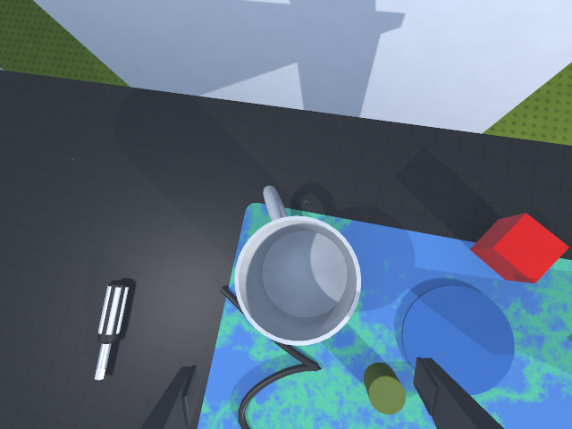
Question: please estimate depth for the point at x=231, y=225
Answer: 318mm.

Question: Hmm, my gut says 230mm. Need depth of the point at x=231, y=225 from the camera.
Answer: 318mm.

